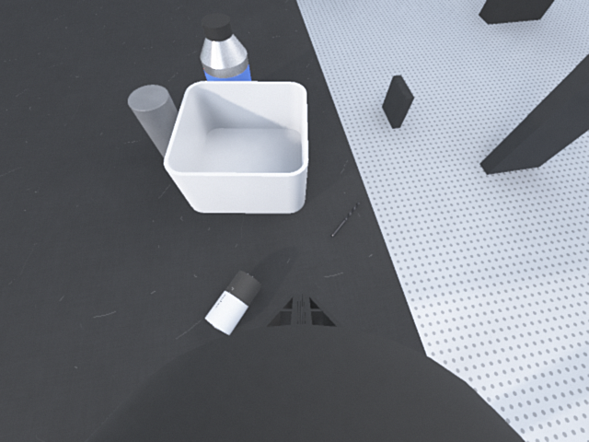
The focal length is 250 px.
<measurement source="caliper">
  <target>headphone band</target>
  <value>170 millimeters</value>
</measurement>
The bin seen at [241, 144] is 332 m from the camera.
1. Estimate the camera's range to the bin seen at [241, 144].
332 m can't be right. It looks like about 332 millimeters.
